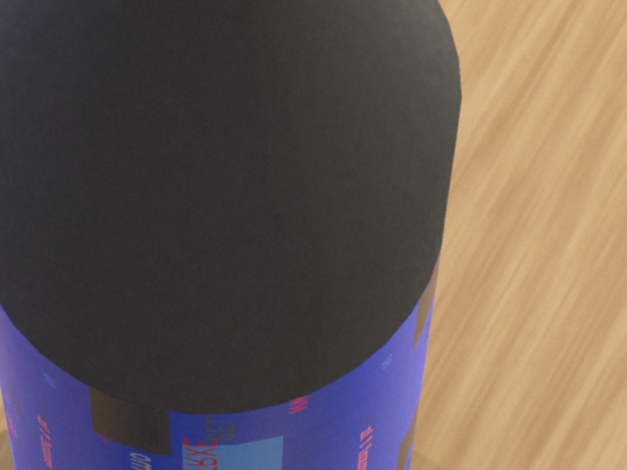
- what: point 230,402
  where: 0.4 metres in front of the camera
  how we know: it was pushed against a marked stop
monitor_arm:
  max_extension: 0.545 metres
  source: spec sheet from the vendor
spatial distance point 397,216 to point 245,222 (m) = 0.023
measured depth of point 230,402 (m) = 0.4
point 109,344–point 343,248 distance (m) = 0.036
